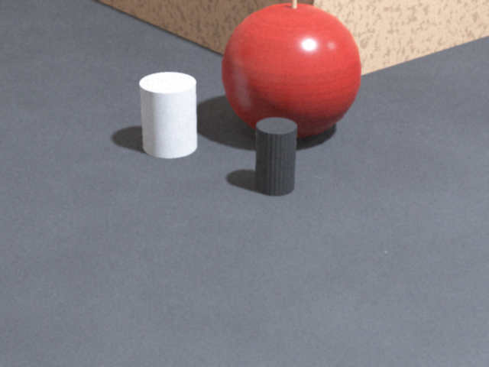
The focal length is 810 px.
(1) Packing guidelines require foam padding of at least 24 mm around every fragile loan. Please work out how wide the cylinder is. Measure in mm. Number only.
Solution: 26
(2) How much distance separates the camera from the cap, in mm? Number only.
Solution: 346
